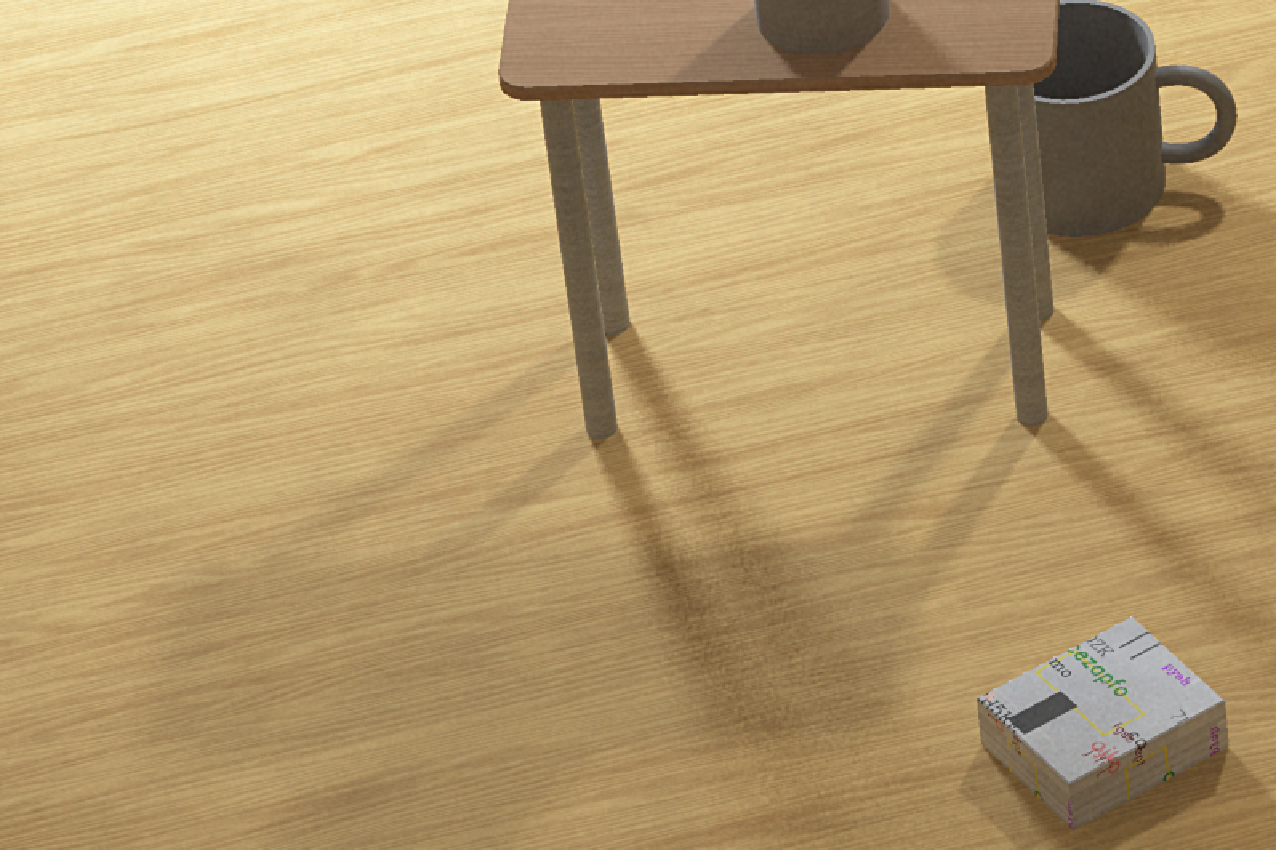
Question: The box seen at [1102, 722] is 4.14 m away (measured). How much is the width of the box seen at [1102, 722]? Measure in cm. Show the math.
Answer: Distance from the camera ≈ 414.0 cm (as stated)
Edges: (1011, 771), (1193, 673)
Span in pixels = √((1193 - 1011)² + (771 - 673)²) = 207 px
Focal length ≈ 8010 px
Real span = distance from the camera × span in pixels / focal length = 414.0 × 207 / 8010 = 10.7 cm
